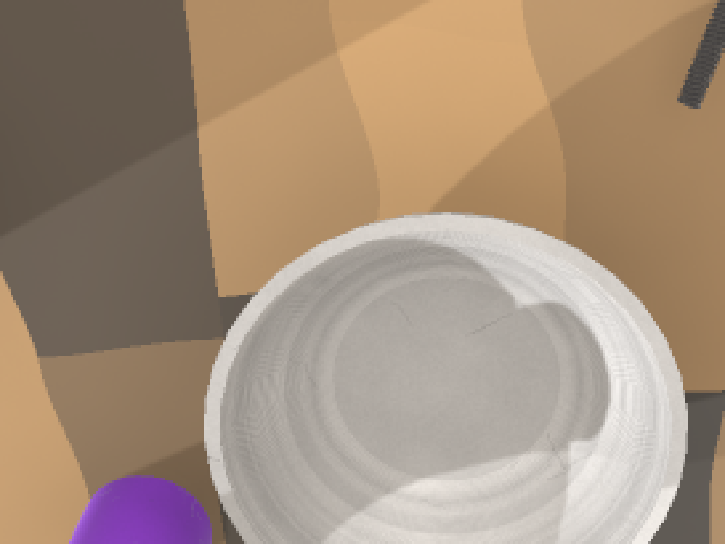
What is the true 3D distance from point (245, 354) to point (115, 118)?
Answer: Close to 5.3cm.
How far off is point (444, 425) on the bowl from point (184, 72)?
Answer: Close to 9cm.
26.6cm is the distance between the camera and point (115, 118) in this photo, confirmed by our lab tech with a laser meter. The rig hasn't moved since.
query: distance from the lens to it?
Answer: You said it's 26.6cm.
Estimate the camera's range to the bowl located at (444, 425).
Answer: The depth is 28.2cm.
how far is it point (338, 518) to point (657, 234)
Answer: I get 9.1cm.
